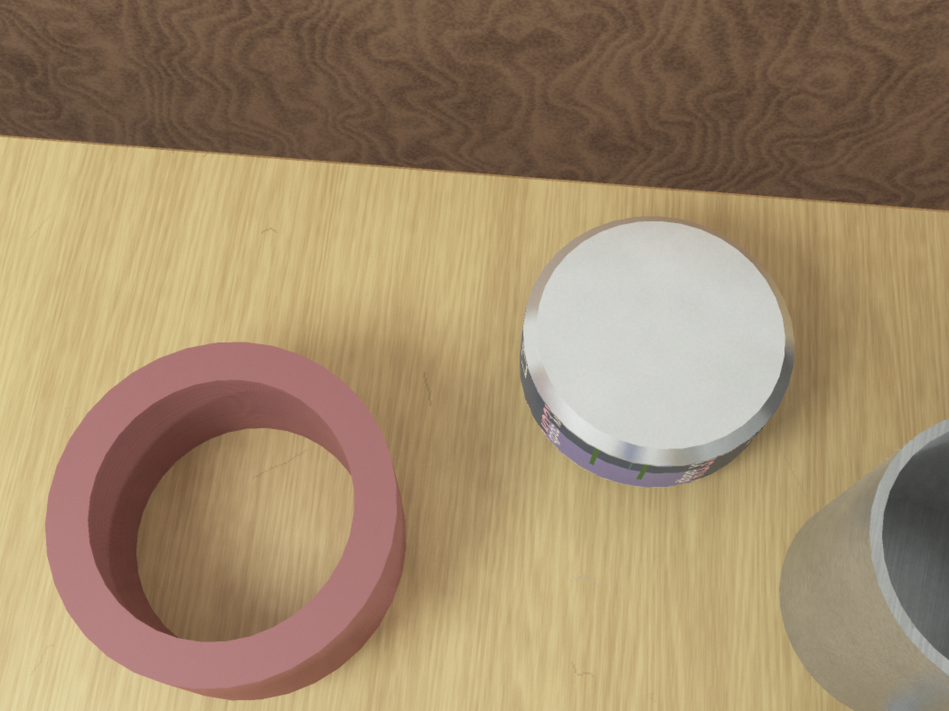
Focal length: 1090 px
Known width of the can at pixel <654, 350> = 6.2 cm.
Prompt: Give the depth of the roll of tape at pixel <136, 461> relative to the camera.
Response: 25.2 cm

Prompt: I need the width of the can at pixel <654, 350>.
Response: 6.2 cm

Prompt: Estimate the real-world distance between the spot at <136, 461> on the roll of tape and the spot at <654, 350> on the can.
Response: 12.3 cm

